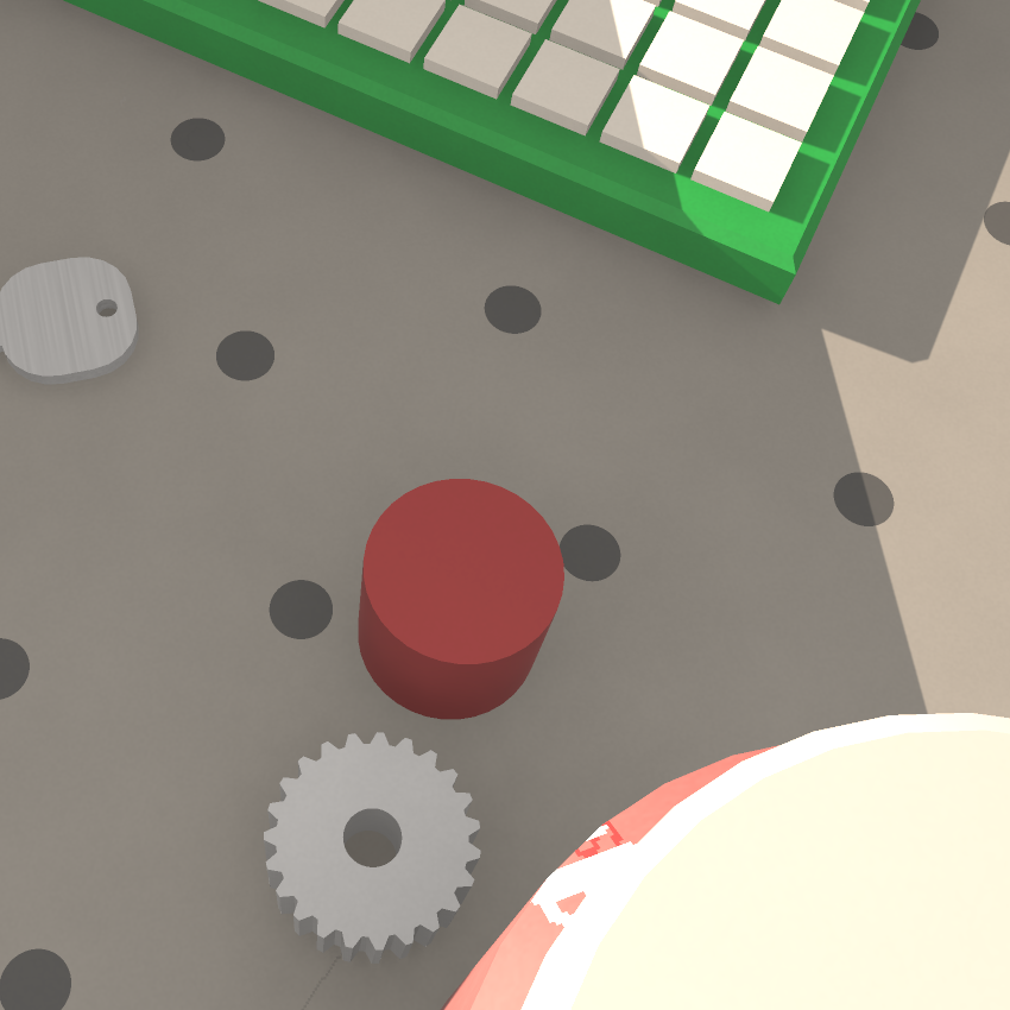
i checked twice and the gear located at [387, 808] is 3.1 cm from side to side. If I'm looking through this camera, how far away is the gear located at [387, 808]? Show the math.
Actual size = 3.1 cm (as stated)
Opposite edges: (267, 852), (471, 843)
Apparent size = √((471 - 267)² + (852 - 843)²) = 204 px
Focal length ≈ 1380 px
Distance = focal length · actual size / apparent size = 1380 · 3.1 / 204 = 21.0 cm
